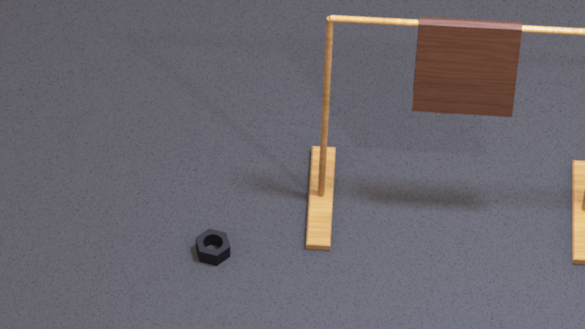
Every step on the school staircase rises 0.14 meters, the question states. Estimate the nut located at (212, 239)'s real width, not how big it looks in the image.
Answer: The width across the nut located at (212, 239) works out to 0.04 meters.
